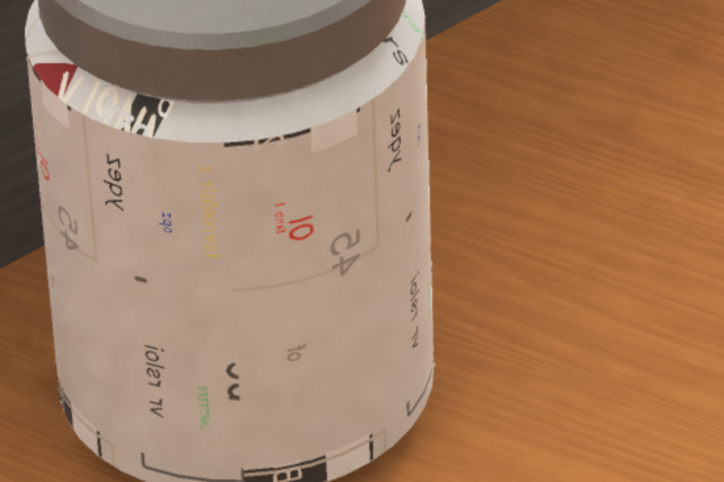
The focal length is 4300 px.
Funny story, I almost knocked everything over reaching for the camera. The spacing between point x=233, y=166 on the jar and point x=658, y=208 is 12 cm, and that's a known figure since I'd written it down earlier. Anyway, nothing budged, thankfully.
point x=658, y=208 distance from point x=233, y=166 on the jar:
12 cm.
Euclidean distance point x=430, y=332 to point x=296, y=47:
7 cm.
